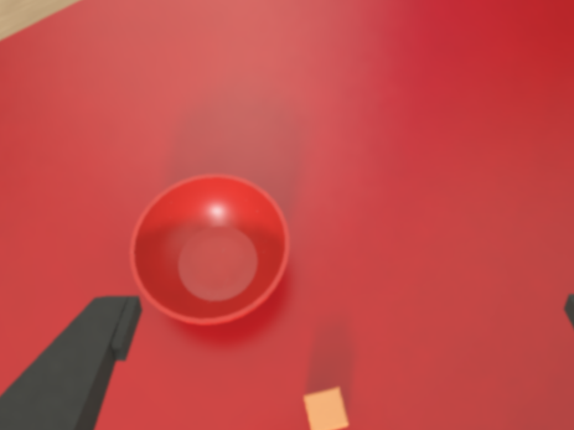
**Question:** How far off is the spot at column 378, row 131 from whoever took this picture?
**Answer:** Somewhere near 49.3 cm.

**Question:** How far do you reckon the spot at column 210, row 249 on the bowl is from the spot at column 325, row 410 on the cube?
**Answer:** That's roughly 15.2 cm.

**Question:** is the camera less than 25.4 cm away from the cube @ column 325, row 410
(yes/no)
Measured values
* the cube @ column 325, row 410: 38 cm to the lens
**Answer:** No.

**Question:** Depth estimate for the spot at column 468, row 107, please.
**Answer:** 50.3 cm.

